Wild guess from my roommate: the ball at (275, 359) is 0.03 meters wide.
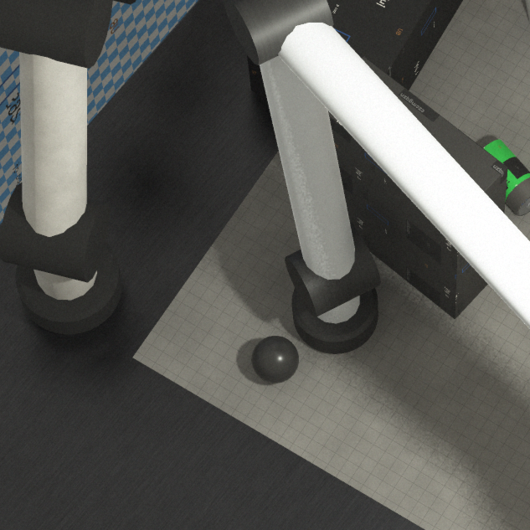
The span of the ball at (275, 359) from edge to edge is 0.04 meters.
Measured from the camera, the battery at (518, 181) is 2.29 meters away.
